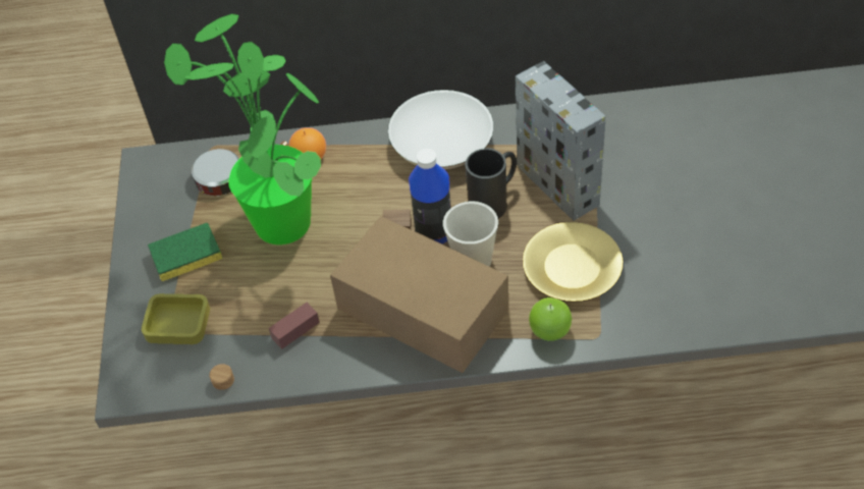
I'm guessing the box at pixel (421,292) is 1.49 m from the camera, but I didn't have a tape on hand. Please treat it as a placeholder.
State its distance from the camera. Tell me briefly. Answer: Around 1.77 m.
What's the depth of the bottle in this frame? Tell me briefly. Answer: It's 1.84 m away.
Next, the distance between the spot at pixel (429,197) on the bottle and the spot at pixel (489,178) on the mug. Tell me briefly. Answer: Close to 0.11 m.
